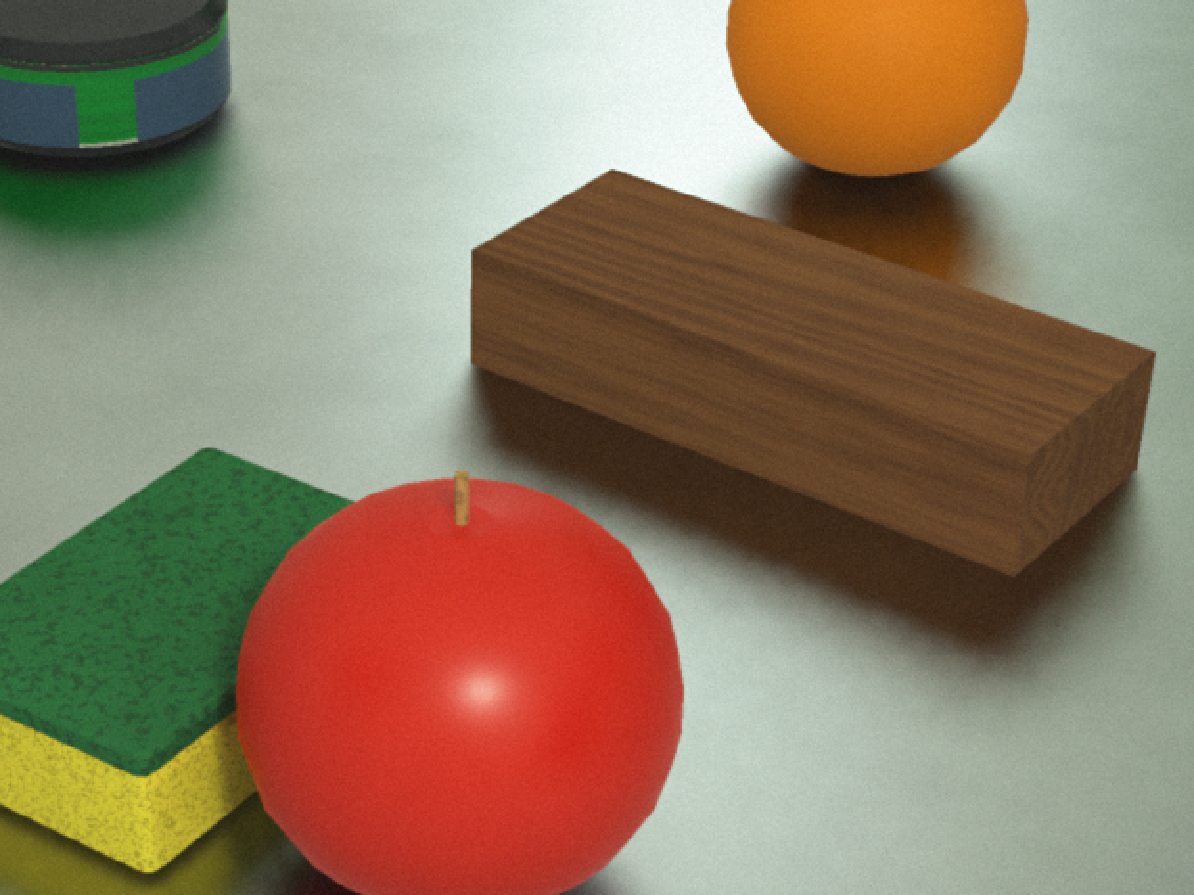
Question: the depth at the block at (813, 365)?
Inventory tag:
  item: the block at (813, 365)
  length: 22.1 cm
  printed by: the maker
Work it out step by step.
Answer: Physical size = 22.1 cm (your figure)
Opposite edges: (472, 254), (1125, 478)
Apparent size = √((1125 - 472)² + (478 - 254)²) = 690 px
Focal length ≈ 2880 px
Distance from the camera = focal length × physical size / apparent size = 2880 × 22.1 / 690 = 92.2 cm
